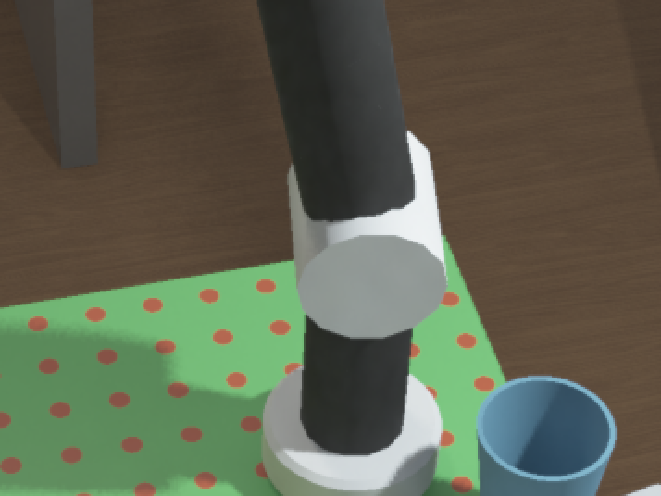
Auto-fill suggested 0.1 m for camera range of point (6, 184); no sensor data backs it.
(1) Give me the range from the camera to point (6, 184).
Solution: 2.81 m
